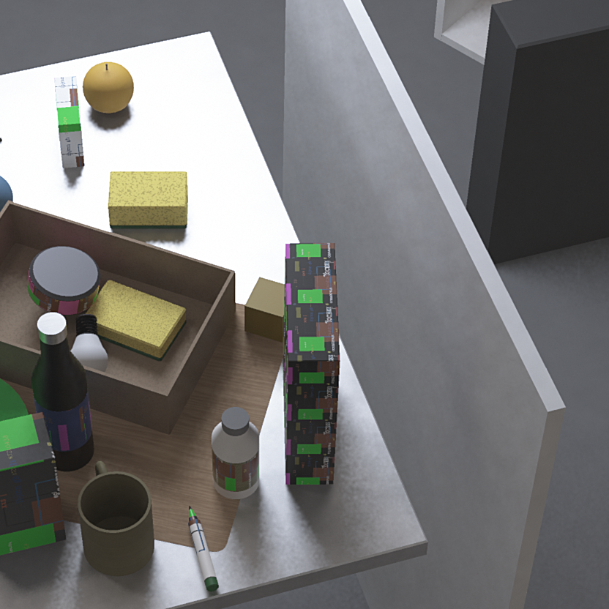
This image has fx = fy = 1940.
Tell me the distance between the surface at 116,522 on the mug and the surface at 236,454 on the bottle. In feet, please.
0.5
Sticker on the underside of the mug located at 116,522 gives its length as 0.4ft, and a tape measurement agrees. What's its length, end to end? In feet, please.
0.4
